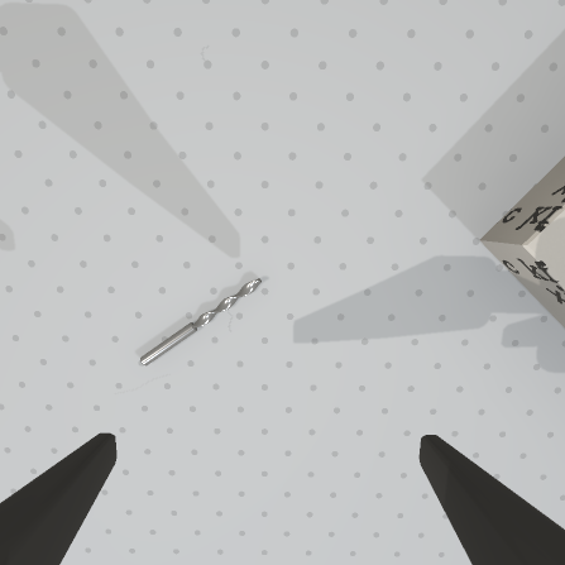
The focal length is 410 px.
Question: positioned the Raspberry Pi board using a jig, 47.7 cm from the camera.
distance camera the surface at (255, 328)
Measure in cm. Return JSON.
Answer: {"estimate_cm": 14.8}

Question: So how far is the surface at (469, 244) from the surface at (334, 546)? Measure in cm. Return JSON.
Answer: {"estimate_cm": 13.1}

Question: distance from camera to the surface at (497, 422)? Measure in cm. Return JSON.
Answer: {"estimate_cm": 15.5}

